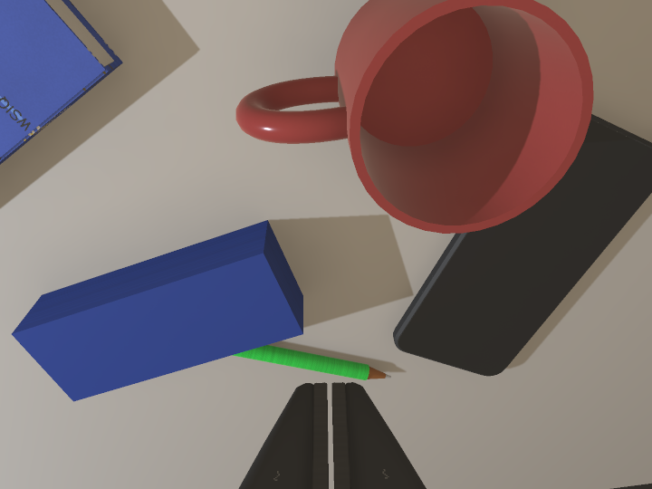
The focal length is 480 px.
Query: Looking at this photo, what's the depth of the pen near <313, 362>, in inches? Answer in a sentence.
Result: In camera coordinates, the pen near <313, 362> has a depth of 10.9 inches.
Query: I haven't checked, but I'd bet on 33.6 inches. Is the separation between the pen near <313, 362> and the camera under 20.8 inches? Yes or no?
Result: Yes
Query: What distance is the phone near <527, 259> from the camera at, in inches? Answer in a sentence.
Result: Relative to the camera, the phone near <527, 259> sits at a depth of 9.7 inches.
